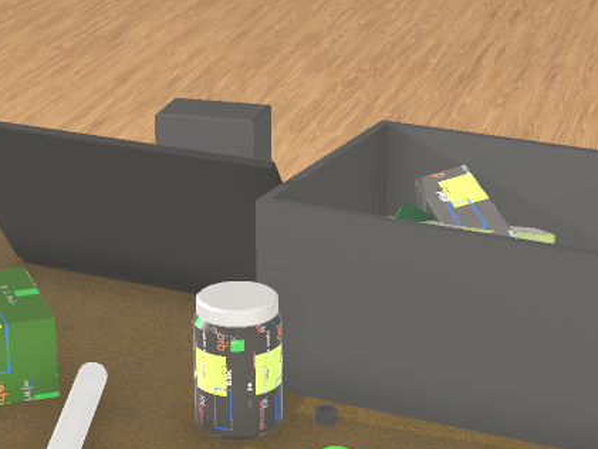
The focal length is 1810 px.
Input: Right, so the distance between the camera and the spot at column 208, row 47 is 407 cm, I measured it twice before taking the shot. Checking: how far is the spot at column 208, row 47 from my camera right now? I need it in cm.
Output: 407 cm
